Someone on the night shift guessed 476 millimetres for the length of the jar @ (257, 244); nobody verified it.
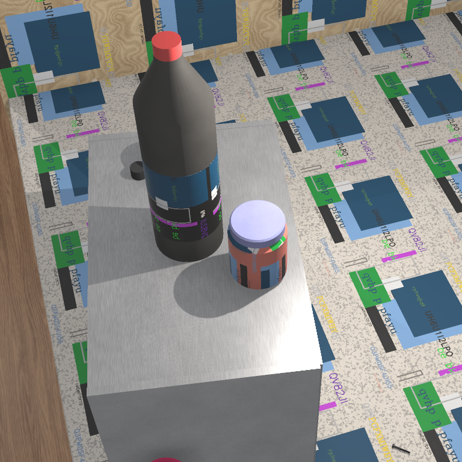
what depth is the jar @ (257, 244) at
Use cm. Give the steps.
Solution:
Real size ≈ 10.9 cm
Edges: (257, 200), (257, 289)
Size in pixels = 289 - 200 = 89 px
Focal length ≈ 860 px
Depth = focal length × real size / size in pixels = 860 × 10.9 / 89 = 105.3 cm
